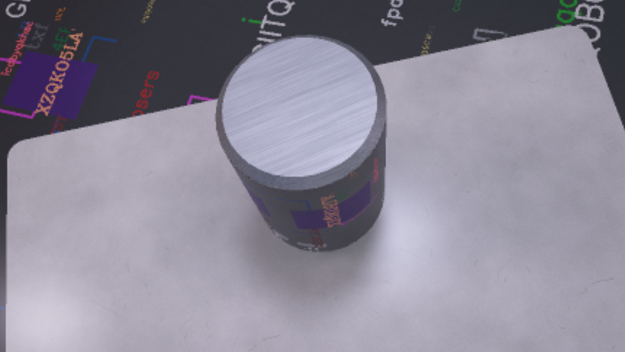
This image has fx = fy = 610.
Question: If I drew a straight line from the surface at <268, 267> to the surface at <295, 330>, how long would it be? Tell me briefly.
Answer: 0.039 metres or so.

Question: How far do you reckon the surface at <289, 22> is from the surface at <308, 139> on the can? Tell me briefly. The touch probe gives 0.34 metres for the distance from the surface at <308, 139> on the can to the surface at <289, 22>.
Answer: I get 0.34 metres.

